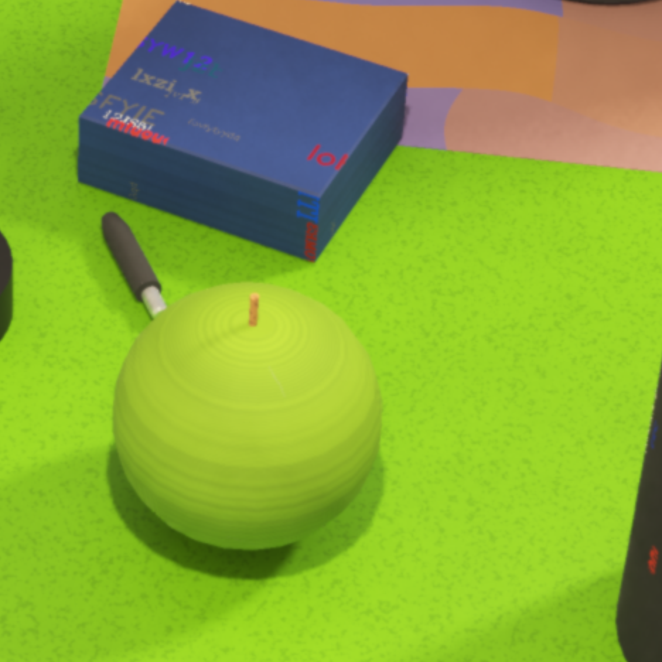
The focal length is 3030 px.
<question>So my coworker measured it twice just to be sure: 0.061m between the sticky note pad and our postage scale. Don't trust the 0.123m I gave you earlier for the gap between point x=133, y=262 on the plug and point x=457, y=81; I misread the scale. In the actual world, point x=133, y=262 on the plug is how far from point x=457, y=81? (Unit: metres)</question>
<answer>About 0.151m</answer>
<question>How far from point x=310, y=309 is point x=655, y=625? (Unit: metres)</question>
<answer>About 0.127m</answer>
